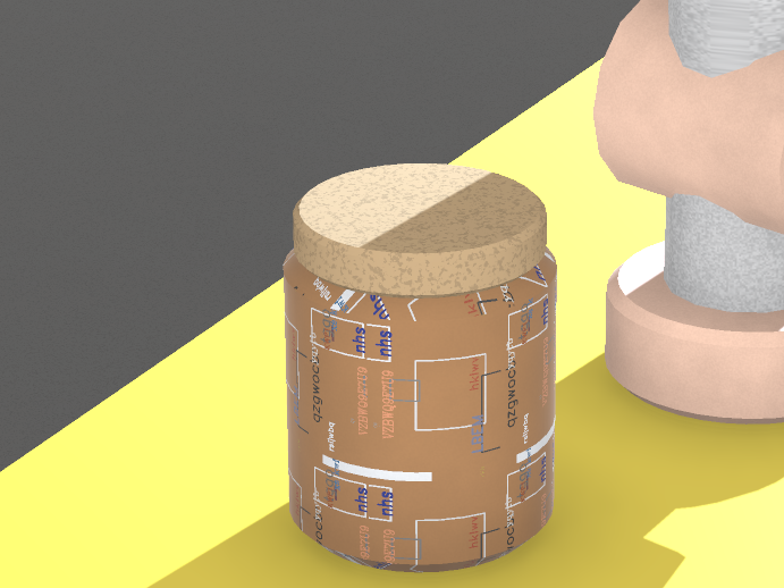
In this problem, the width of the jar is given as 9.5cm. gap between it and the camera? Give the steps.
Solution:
True size = 9.5 cm (your figure)
Endpoints: (286, 367), (555, 367)
Size in the image = 555 - 286 = 269 px
Focal length: about 3300 px
Distance from the camera = focal length * true size / size in the image = 3300 * 9.5 / 269 = 116.5 cm
